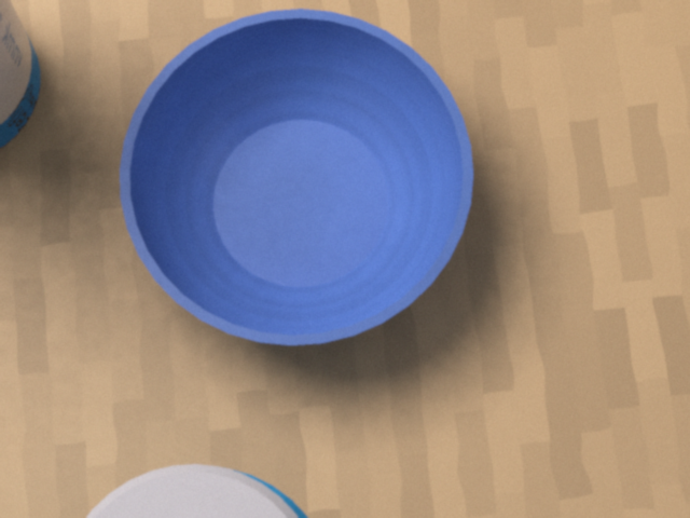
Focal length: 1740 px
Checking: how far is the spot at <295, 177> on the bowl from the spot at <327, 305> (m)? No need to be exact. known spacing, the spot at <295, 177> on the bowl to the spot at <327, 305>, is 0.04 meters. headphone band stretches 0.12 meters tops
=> 0.04 meters
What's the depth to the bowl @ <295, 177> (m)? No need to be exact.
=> 0.49 meters
